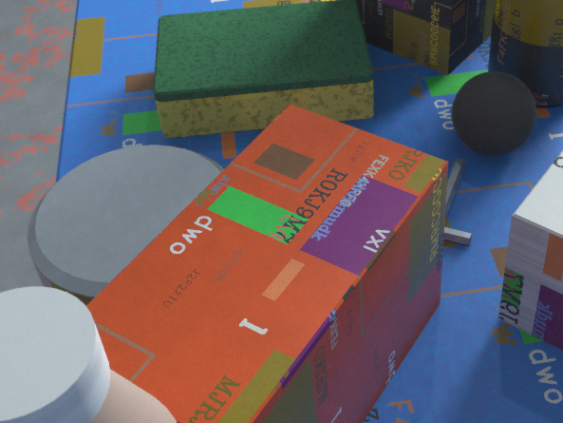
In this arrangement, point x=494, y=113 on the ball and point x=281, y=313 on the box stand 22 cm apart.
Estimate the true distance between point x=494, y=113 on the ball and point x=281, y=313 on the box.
22 cm.
